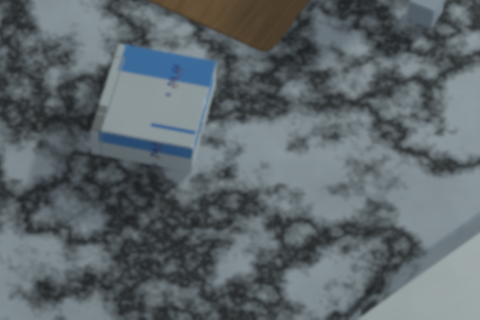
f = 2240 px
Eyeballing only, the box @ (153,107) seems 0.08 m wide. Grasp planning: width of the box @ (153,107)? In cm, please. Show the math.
Depth ≈ 169.5 cm
Opposite edges: (102, 97), (205, 117)
Size in pixels = √((205 - 102)² + (117 - 97)²) = 105 px
True size = depth · size in pixels / focal length = 169.5 · 105 / 2240 = 7.9 cm
